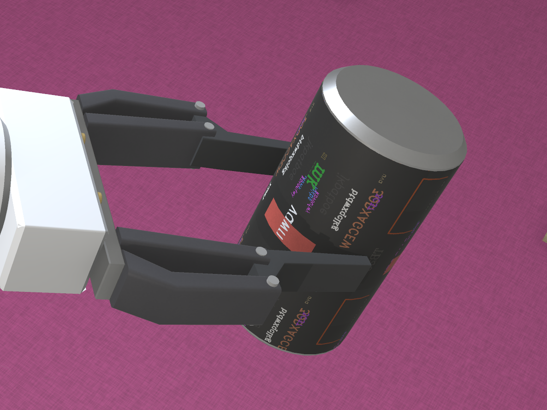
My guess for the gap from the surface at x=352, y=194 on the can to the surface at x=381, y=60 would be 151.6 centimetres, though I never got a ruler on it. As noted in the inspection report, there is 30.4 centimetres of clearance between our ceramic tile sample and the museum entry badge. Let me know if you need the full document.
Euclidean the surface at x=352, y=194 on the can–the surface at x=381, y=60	170.3 centimetres
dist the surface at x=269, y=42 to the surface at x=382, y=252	168.4 centimetres
